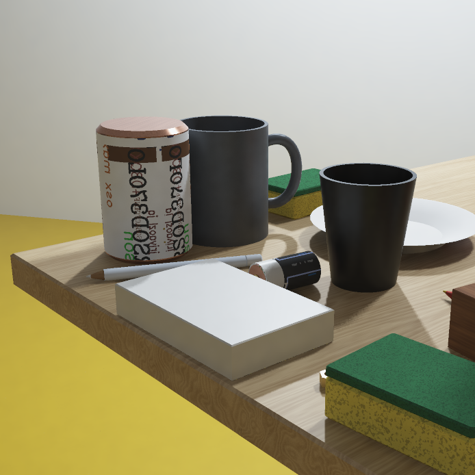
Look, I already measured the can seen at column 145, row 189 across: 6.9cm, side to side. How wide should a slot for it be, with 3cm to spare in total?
9.9cm
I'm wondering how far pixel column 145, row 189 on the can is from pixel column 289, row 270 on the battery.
13.2cm
